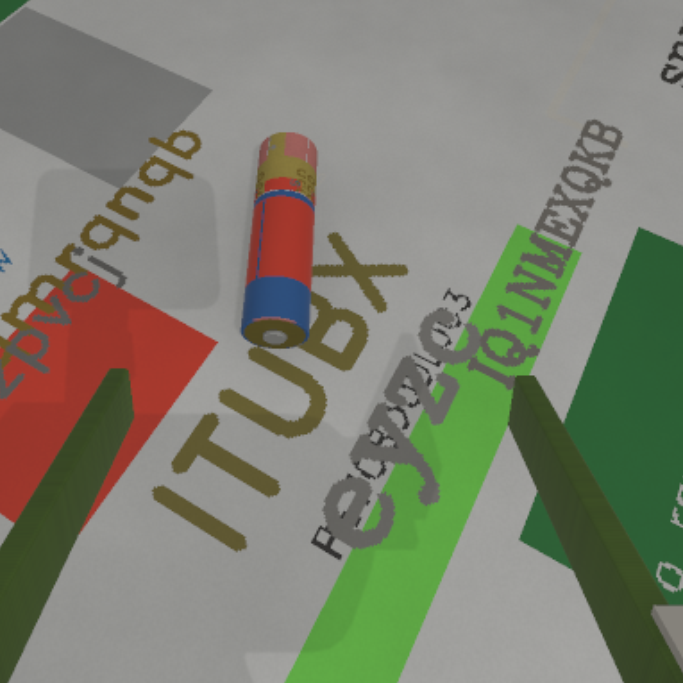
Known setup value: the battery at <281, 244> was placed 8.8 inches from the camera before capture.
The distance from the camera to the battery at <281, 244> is 8.8 inches.
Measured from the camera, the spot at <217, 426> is 8.5 inches away.
